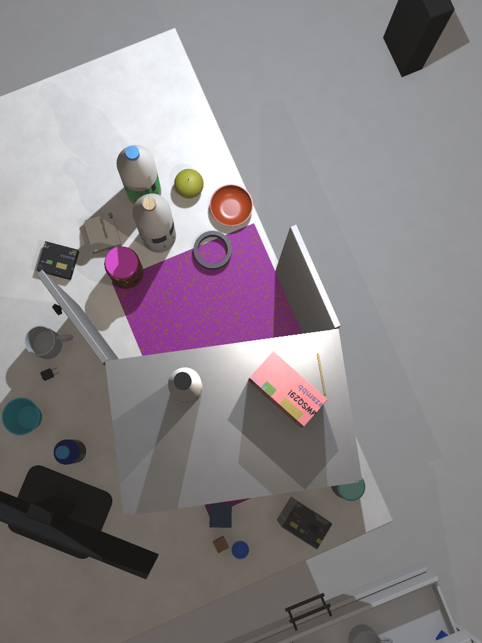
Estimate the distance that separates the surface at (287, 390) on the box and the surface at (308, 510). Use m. 0.46
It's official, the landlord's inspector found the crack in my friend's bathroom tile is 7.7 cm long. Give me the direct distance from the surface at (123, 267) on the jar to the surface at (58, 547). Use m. 0.69
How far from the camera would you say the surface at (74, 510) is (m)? 2.11
